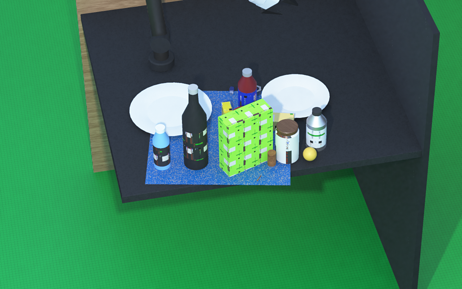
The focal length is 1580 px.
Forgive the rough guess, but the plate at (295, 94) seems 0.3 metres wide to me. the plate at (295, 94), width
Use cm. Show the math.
Distance ≈ 511.4 cm
Edge pixels: (264, 87), (327, 103)
Size in pixels = sqrt((327 - 264)^2 + (103 - 87)^2) = 65 px
Physical size = distance * size in pixels / focal length = 511.4 * 65 / 1580 = 21.0 cm
